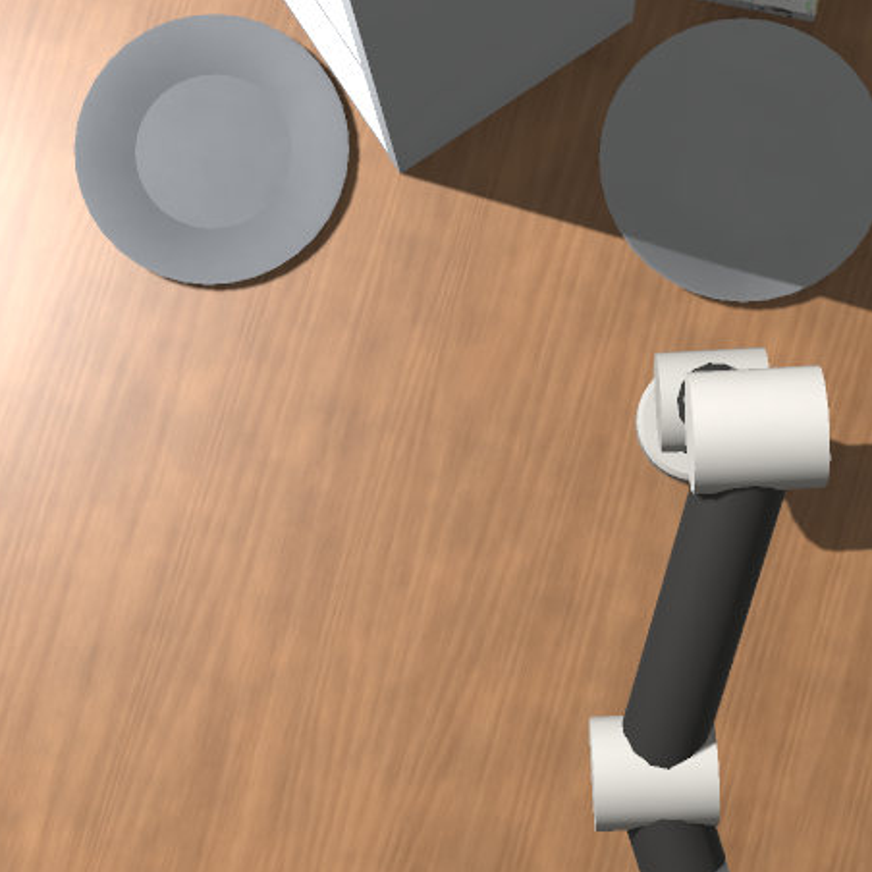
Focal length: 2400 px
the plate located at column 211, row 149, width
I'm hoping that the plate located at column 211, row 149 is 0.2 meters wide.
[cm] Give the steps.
Distance ≈ 195.6 cm
Opposite edges: (76, 149), (348, 149)
Size in the image = 348 - 76 = 272 px
True size = distance × size in the image / focal length = 195.6 × 272 / 2400 = 22.2 cm
